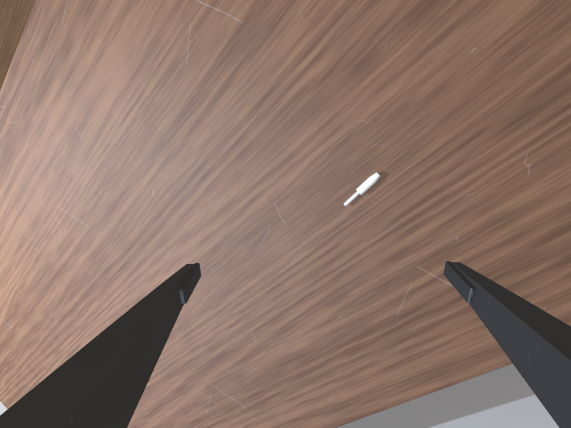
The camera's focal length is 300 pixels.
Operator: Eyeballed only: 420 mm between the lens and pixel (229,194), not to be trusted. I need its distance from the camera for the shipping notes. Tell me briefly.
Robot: Pixel (229,194) sits 320 mm from the camera.
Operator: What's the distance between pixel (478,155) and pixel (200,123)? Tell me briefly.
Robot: In the real scene, pixel (478,155) and pixel (200,123) are separated by 255 mm, point to point.
